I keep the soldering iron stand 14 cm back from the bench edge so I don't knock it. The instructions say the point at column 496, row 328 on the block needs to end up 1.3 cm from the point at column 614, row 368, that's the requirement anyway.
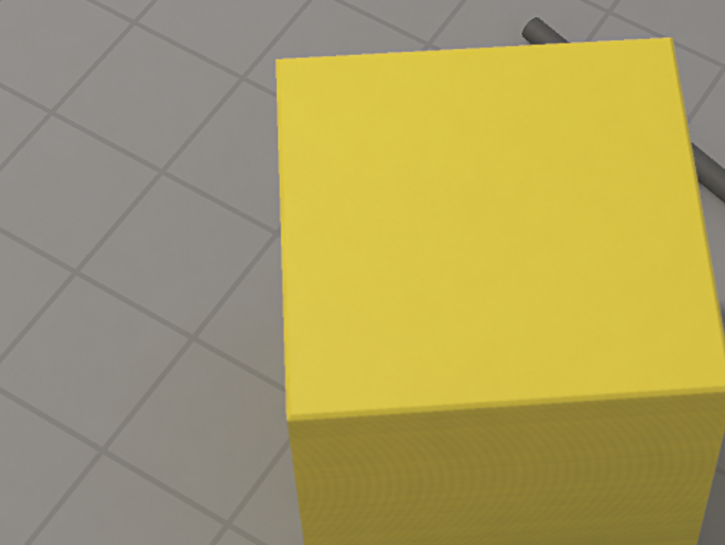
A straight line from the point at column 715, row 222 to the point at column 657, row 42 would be 7 cm long.
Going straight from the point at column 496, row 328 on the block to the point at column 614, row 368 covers 1.6 cm.
